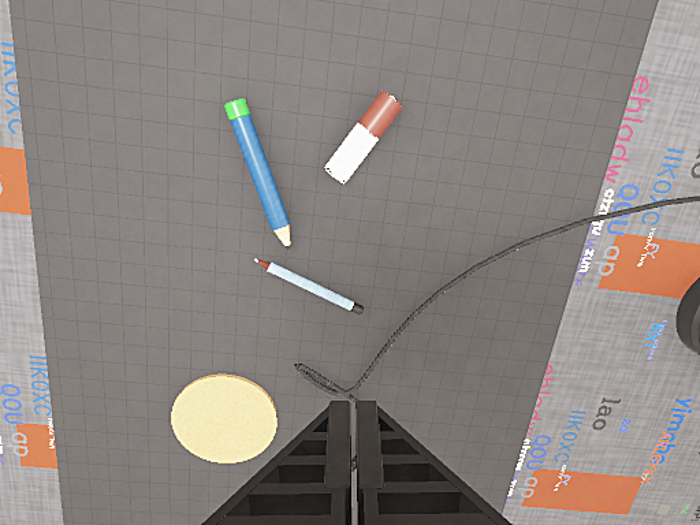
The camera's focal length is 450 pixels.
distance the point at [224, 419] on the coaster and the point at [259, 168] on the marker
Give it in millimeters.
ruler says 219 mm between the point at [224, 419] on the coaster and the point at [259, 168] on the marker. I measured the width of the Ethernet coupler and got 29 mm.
219
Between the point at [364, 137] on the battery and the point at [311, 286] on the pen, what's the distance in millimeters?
119
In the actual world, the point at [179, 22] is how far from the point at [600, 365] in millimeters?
423
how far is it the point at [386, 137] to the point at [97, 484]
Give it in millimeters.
398
